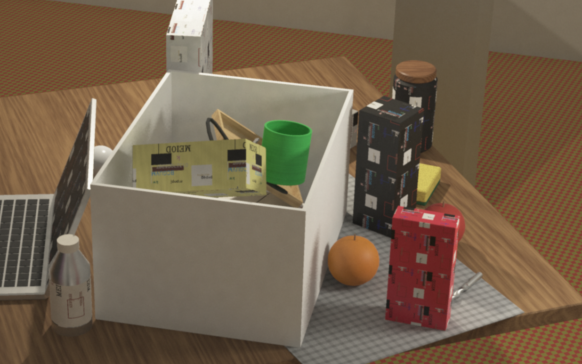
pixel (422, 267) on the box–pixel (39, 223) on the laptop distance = 0.63 meters
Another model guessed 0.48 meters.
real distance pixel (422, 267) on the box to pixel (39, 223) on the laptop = 0.63 meters
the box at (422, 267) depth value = 2.03 meters
